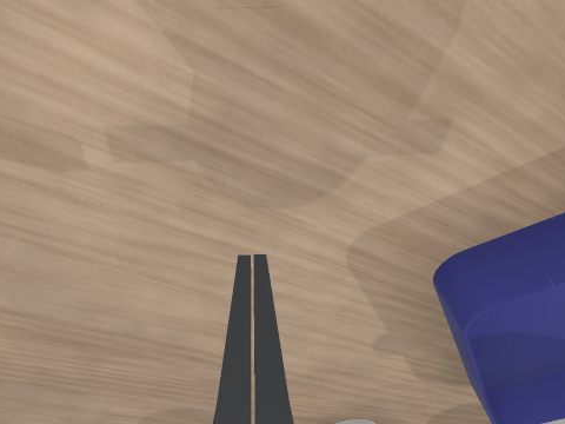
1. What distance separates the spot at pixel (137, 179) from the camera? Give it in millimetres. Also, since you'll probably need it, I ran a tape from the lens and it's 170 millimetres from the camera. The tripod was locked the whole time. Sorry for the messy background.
170 millimetres
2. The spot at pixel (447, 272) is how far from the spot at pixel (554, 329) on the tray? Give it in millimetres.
~157 millimetres
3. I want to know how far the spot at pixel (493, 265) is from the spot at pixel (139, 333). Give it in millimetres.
~254 millimetres
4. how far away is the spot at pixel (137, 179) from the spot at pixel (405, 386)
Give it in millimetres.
~349 millimetres
